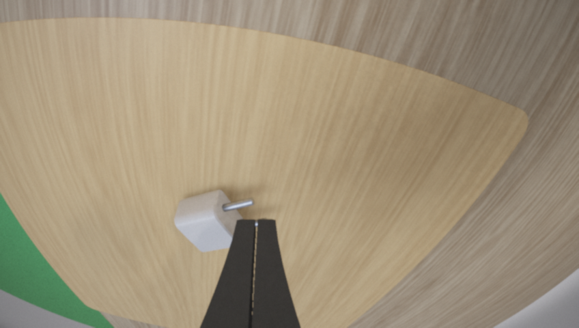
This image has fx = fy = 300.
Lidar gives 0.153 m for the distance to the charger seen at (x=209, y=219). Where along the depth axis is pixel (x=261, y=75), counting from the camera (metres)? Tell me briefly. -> 0.122 m.
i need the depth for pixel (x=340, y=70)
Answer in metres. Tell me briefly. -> The depth is 0.12 m.
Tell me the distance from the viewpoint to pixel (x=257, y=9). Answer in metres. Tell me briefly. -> That's 0.103 m.
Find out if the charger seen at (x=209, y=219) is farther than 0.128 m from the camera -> Yes.
